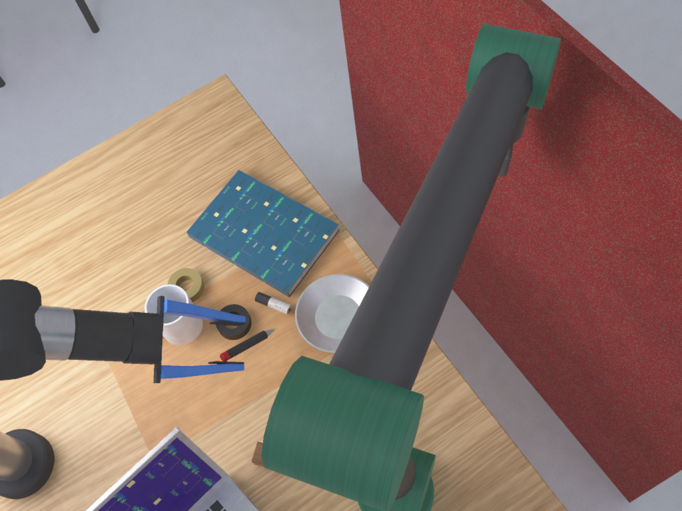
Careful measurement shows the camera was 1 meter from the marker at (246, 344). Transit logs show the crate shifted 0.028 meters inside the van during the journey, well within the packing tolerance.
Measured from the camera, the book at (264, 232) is 1.34 meters away.
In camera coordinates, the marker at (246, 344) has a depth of 1 meter.
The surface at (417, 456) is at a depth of 0.97 meters.
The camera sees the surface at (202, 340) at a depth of 1.27 meters.
